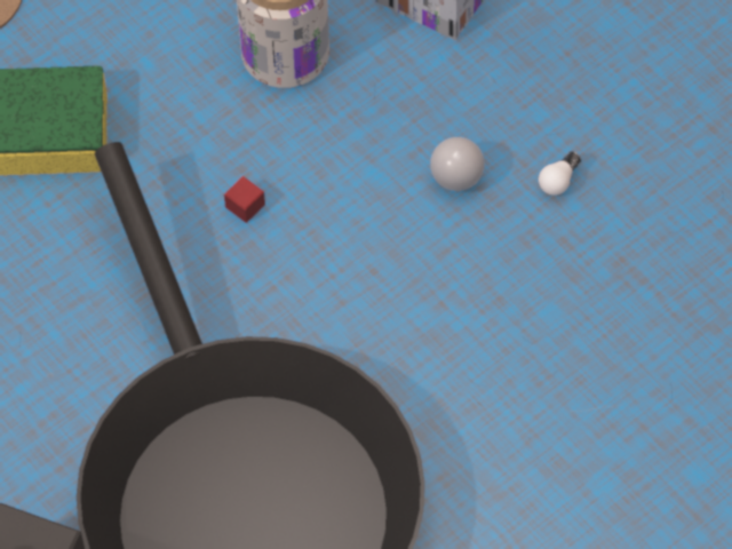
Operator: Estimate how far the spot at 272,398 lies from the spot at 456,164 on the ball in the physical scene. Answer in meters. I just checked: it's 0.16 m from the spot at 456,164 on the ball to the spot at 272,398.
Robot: 0.16
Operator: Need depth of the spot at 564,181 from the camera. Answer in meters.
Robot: 1.56
